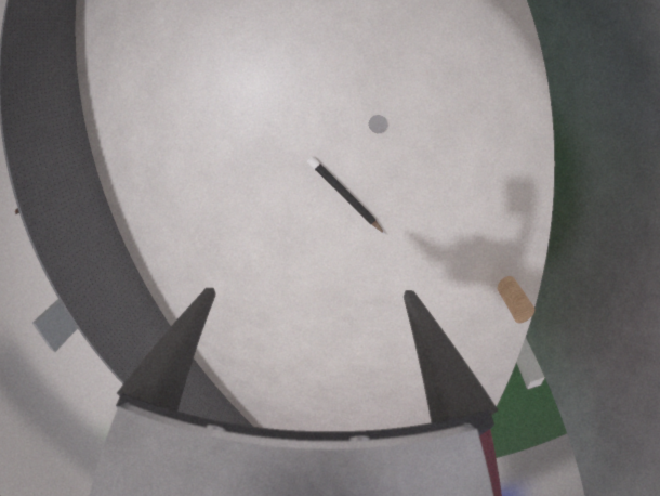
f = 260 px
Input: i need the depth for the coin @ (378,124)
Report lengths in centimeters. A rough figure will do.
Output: 26
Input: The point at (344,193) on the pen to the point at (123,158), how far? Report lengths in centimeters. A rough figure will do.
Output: 39
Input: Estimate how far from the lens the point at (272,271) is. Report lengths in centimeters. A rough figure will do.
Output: 38
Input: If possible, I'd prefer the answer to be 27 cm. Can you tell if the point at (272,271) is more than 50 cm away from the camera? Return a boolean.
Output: false
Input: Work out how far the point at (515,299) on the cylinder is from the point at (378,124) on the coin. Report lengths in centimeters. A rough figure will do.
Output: 29
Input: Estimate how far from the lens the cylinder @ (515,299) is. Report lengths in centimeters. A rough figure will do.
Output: 29
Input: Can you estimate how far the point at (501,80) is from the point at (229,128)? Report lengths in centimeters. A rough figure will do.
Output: 34
